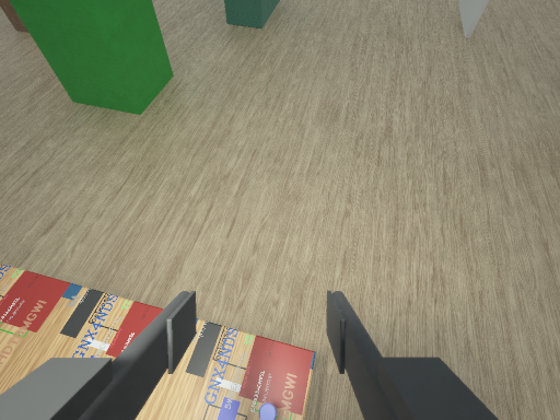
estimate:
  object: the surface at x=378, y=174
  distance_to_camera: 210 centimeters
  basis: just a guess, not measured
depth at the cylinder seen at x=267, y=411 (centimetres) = 34
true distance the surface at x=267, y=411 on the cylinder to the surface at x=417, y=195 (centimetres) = 128.9
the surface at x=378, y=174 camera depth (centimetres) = 147.8
